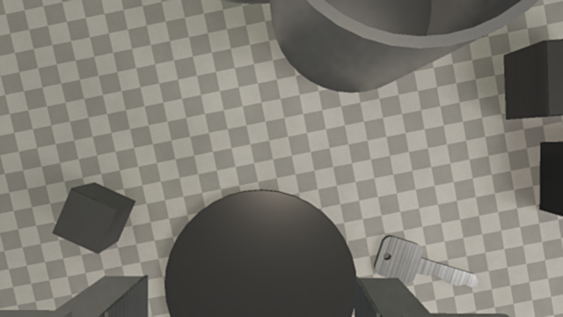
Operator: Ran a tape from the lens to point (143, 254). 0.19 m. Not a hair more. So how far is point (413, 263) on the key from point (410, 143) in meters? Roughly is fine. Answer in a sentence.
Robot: It comes to 0.06 m.
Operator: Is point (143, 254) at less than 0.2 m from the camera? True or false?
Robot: True
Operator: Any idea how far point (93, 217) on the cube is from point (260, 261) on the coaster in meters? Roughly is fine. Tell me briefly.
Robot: 0.08 m
